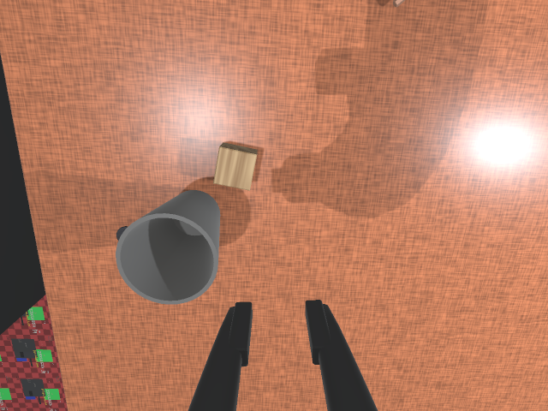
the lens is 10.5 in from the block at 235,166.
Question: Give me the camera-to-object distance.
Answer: 10.5 in.

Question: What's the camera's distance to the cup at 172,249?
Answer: The depth is 11.1 in.

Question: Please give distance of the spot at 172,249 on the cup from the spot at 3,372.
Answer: It comes to 57.8 in.

